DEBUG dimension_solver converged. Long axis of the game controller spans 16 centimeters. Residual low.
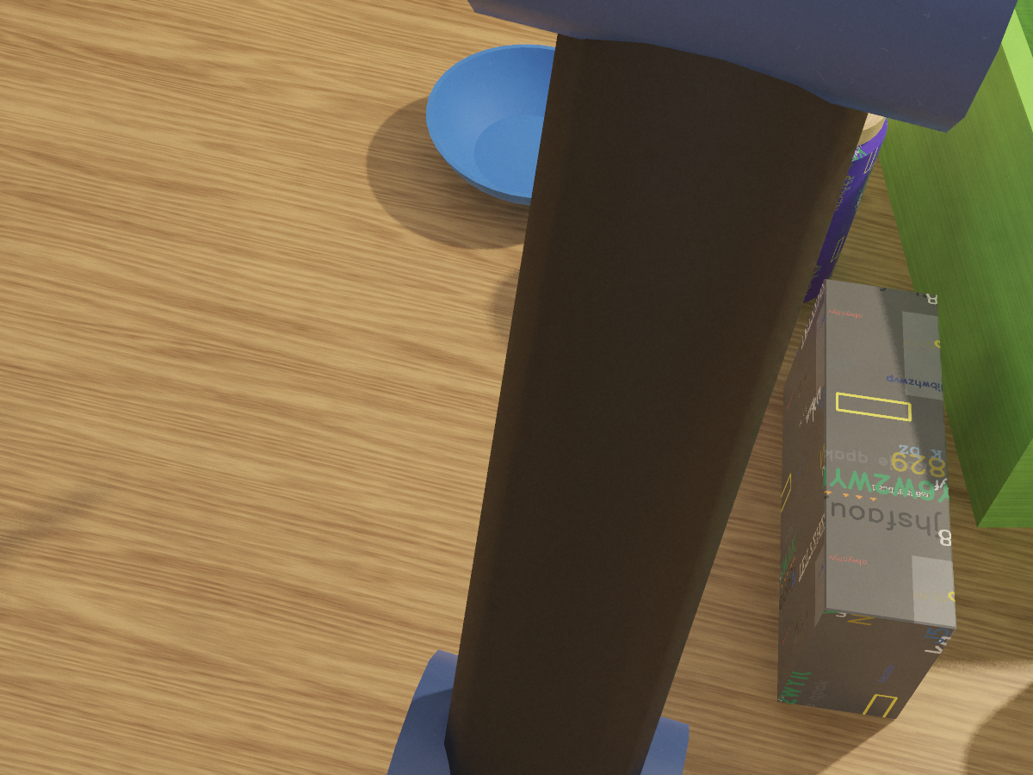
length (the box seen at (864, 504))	21.2 centimeters
